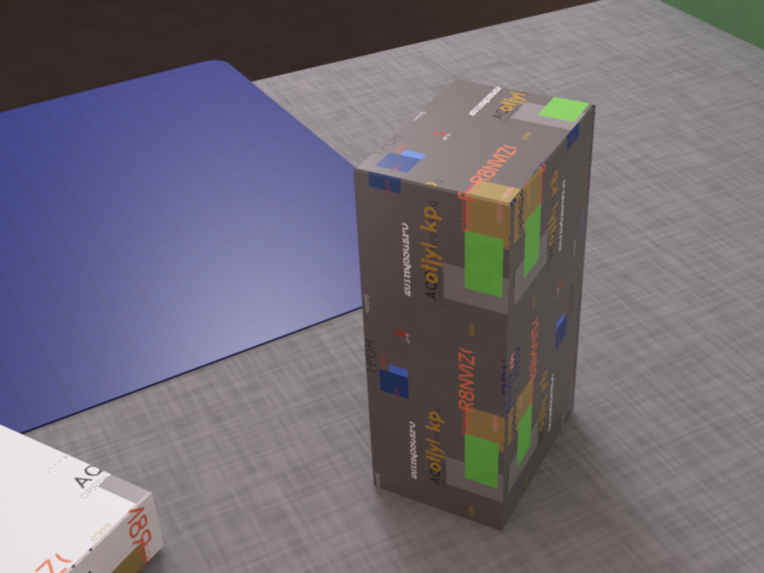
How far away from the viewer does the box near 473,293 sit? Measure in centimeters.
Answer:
41
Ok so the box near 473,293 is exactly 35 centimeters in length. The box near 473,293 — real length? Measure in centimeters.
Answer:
35
